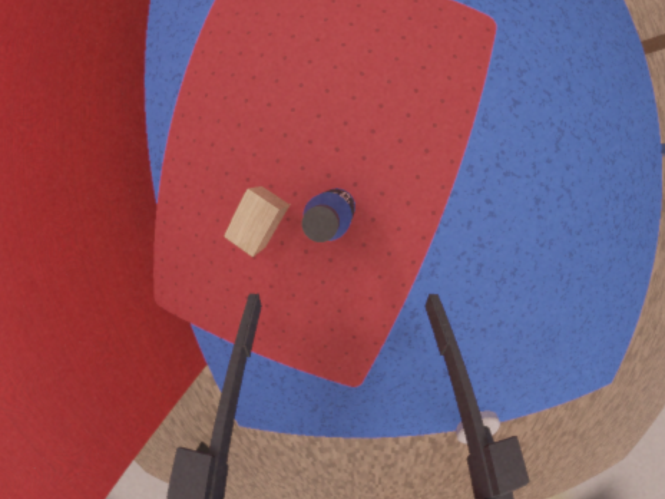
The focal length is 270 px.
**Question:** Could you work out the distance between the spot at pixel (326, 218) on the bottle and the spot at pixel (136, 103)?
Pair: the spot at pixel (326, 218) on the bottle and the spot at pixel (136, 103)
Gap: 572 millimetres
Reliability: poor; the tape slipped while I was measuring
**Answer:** Around 682 millimetres

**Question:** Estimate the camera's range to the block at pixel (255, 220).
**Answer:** Around 295 millimetres

